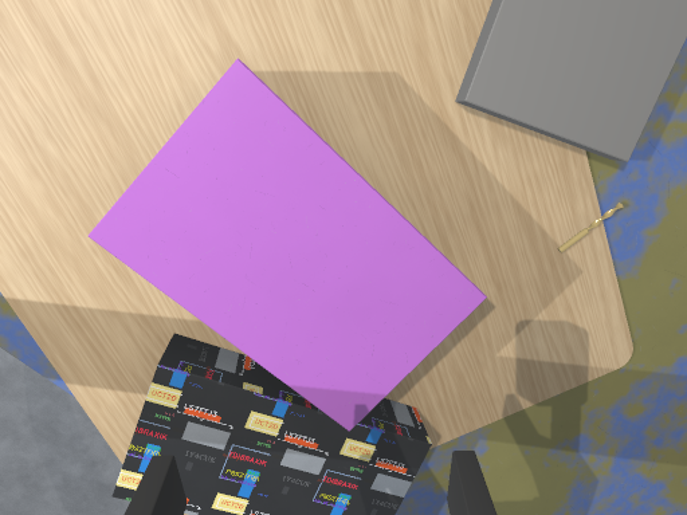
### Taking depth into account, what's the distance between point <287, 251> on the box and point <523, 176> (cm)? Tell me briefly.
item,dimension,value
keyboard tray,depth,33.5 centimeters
roughly 19.3 centimeters

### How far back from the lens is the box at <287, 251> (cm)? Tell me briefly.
I'd estimate 27 centimeters.

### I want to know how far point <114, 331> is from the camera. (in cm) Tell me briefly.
About 35.3 centimeters.

